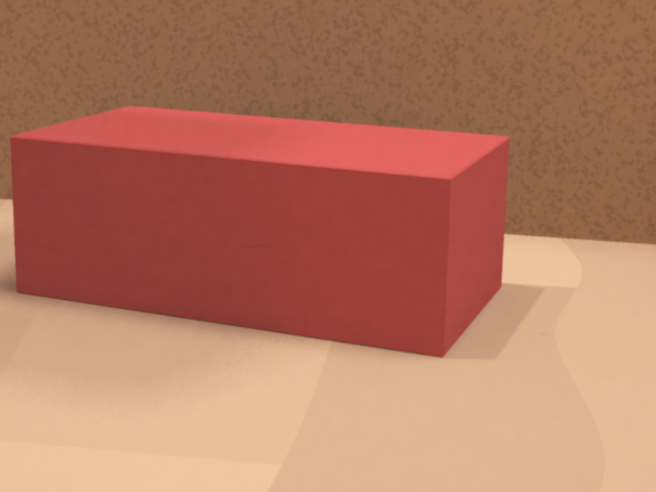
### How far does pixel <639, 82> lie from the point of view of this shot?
28.6 centimetres

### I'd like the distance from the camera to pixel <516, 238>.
29.8 centimetres

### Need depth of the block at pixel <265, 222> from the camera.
22 centimetres

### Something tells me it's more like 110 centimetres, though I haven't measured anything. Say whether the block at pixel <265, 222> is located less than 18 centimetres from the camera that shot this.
no

